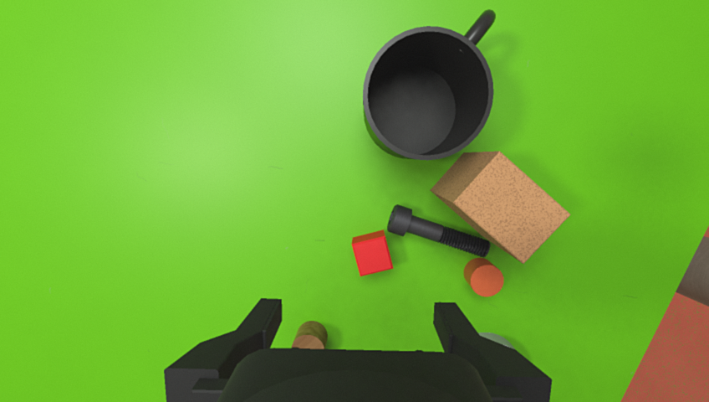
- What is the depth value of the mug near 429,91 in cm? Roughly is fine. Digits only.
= 30
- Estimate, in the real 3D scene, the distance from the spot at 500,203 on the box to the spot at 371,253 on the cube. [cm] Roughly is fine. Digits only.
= 11
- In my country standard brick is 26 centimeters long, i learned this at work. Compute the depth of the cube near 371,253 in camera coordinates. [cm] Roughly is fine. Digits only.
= 30
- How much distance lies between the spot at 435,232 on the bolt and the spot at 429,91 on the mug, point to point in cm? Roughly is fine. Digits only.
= 12
